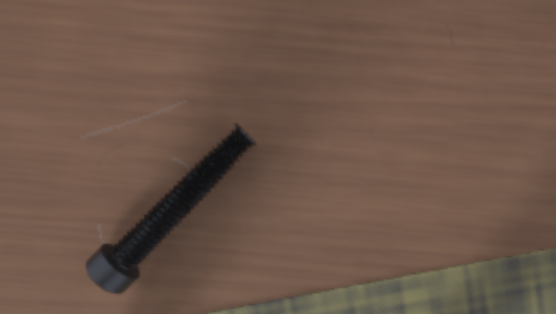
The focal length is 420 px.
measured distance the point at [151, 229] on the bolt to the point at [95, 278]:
0.018 metres
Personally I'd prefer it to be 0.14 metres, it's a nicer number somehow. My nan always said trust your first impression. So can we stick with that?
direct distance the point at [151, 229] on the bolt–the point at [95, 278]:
0.018 metres
